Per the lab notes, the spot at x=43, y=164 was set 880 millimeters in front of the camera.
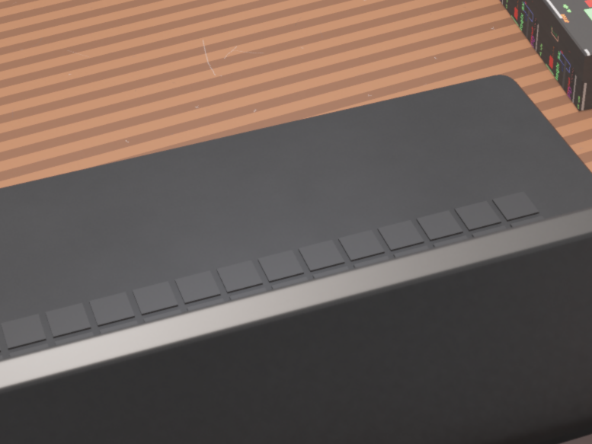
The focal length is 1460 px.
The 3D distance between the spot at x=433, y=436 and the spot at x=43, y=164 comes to 363 millimeters.
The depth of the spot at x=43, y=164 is 880 millimeters.
